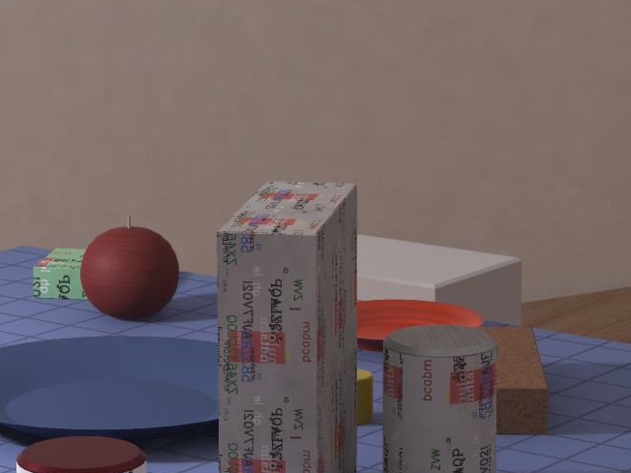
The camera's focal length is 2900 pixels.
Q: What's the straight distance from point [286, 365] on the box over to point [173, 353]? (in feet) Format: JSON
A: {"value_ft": 1.5}
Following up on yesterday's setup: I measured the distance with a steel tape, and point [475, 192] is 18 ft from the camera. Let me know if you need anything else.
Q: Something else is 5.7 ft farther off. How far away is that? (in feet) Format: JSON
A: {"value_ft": 23.7}
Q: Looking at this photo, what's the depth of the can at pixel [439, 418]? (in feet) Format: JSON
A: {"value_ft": 6.2}
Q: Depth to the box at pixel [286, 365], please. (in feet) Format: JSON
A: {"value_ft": 6}
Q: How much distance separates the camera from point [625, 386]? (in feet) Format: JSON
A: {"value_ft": 7.4}
